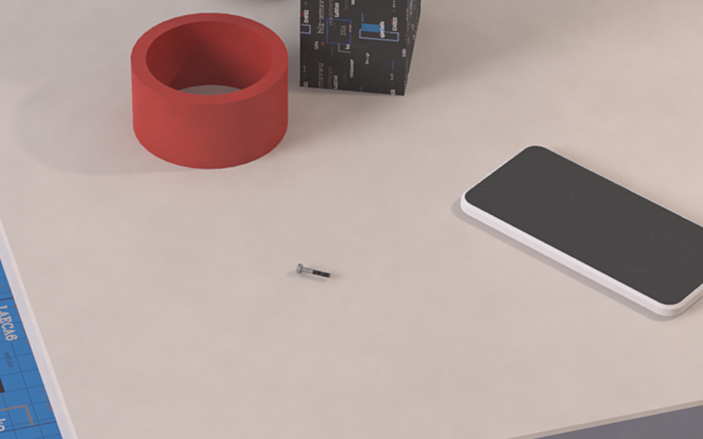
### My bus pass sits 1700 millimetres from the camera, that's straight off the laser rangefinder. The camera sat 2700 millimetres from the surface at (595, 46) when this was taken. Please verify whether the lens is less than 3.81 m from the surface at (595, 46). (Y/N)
Y

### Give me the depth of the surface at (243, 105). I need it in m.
2.53

